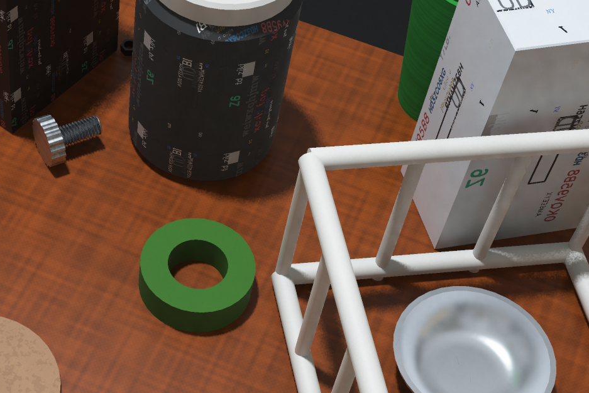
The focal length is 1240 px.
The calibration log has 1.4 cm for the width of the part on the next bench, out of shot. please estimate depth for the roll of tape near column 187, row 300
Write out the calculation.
Actual size ~ 6.0 cm
Endpoints: (140, 264), (252, 286)
Apparent size = sqrt((252 - 140)**2 + (286 - 264)**2) = 114 px
Distance = focal length * actual size / apparent size = 1240 * 6.0 / 114 = 65.3 cm
